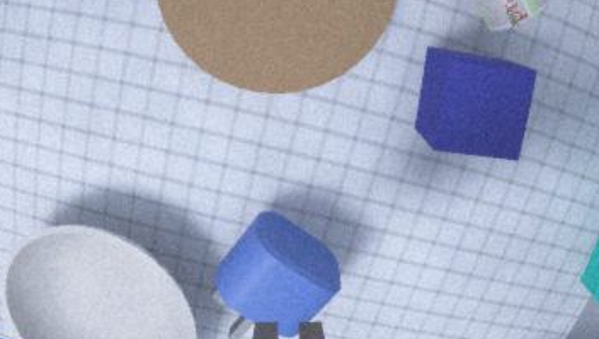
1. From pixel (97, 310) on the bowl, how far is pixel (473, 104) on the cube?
19.1 centimeters
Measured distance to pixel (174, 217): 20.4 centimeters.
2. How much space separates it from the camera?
20.4 centimeters
